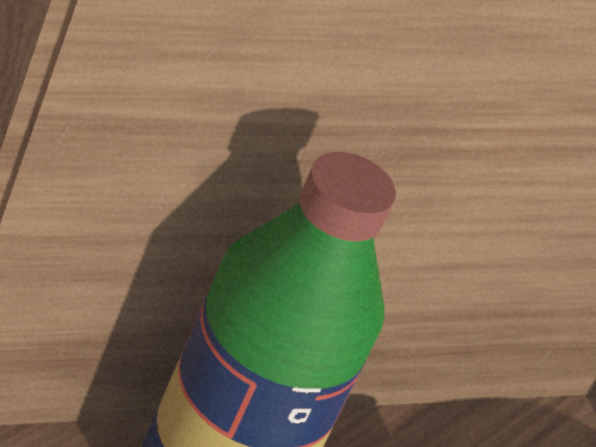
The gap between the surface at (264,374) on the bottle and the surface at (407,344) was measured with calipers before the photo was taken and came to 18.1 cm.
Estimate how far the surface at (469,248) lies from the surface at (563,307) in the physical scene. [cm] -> 8.4 cm
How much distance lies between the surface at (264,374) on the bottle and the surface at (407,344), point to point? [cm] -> No need to estimate: it's 18.1 cm.
